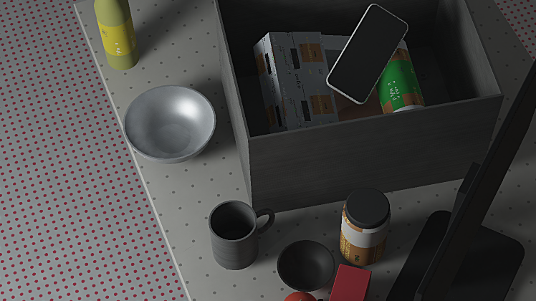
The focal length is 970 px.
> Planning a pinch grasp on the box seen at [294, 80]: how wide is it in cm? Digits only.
11
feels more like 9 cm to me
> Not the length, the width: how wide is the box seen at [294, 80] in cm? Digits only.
11
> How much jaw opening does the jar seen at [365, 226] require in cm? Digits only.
7
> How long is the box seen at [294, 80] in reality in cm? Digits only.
15
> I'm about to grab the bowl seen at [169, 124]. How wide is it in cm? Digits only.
16
